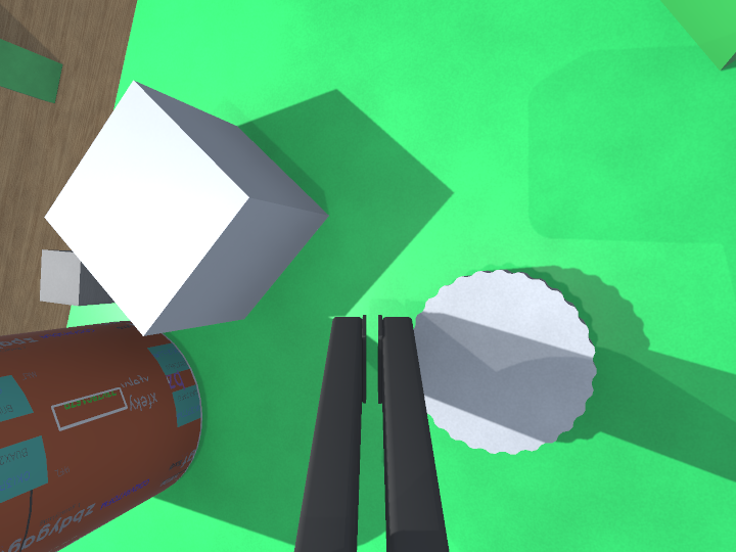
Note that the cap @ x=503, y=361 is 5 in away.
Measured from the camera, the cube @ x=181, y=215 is 5 in away.
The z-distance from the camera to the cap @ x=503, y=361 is 5 in.
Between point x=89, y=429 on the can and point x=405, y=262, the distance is 4 in.
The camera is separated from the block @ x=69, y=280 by 7 in.
